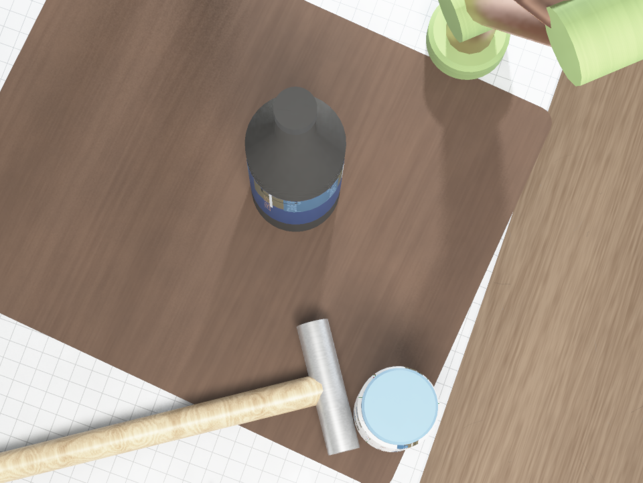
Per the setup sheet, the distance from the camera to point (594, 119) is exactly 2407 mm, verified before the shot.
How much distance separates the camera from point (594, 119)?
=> 2407 mm.
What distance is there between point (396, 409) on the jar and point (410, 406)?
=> ~12 mm.
